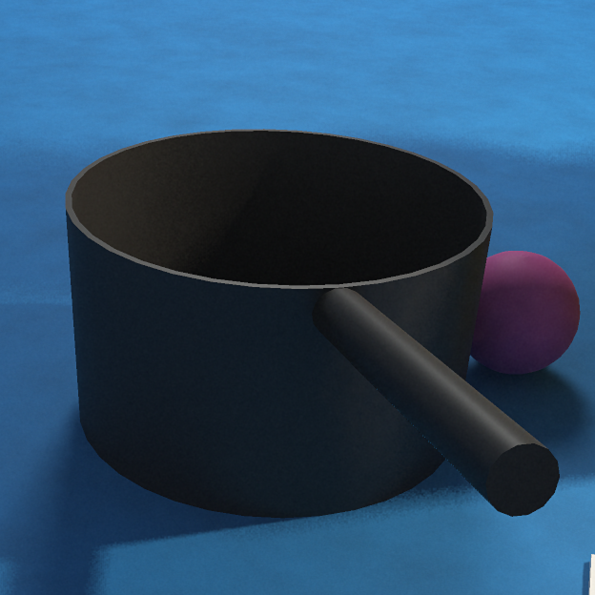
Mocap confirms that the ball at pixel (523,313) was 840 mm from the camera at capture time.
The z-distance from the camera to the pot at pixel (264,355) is 665 mm.
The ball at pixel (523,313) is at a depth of 840 mm.
